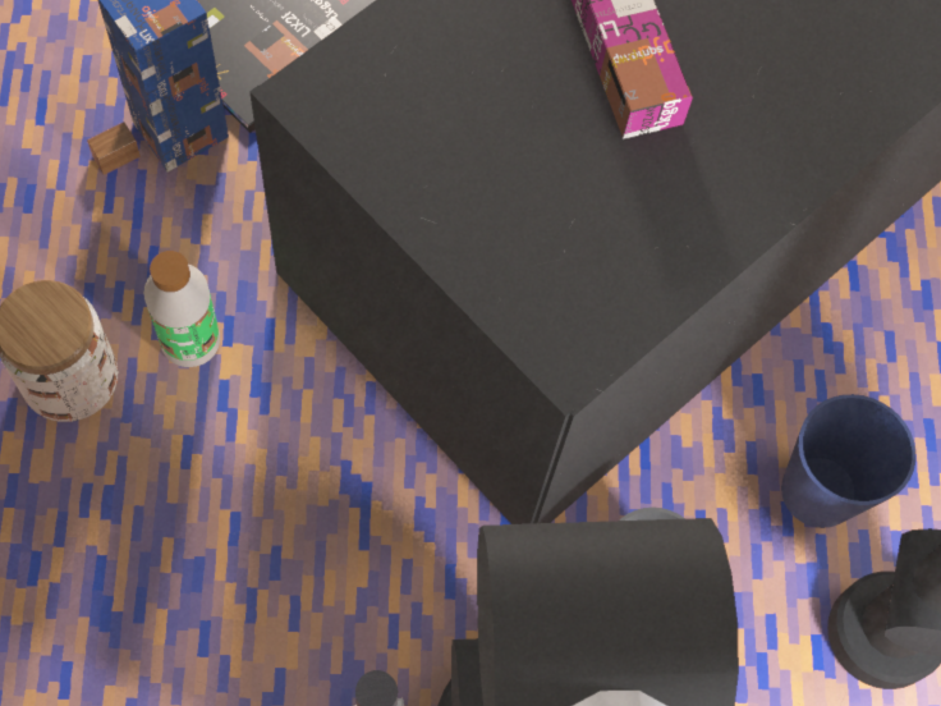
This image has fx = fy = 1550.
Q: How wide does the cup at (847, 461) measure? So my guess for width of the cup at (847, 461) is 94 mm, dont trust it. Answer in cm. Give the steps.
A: Distance: about 122.1 cm
Edge pixels: (781, 487), (906, 425)
Size in pixels = sqrt((906 - 781)^2 + (487 - 425)^2) = 140 px
Actual size = distance * size in pixels / focal length = 122.1 * 140 / 1550 = 11.0 cm
